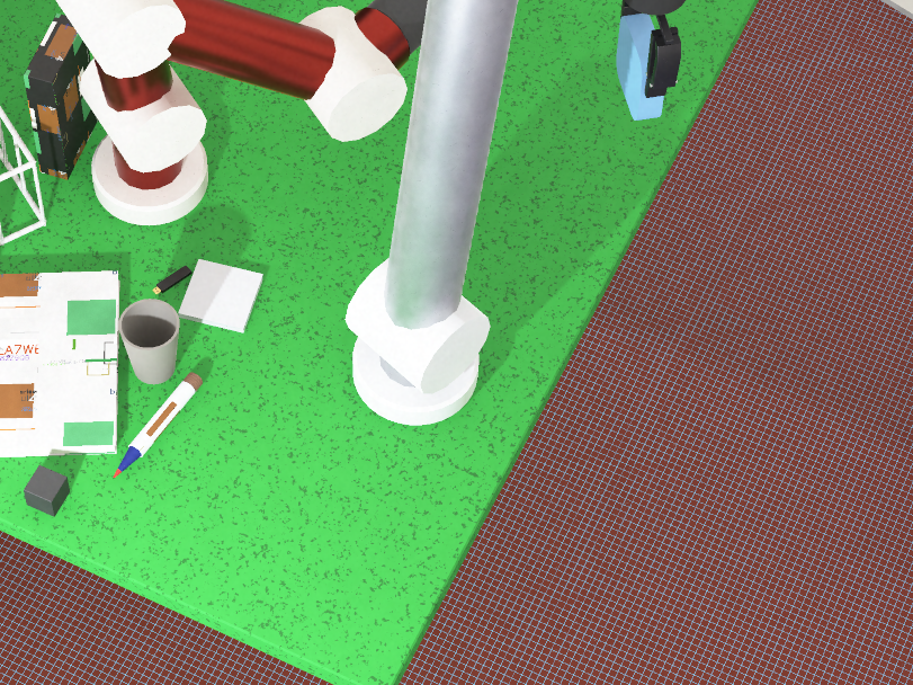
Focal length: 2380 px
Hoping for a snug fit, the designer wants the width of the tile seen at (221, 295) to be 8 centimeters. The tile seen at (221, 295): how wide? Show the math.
Depth ≈ 266.5 cm
Edges: (188, 287), (253, 304)
Size in pixels = √((253 − 188)² + (304 − 287)²) = 67 px
True size = depth × size in pixels / focal length = 266.5 × 67 / 2380 = 7.5 cm
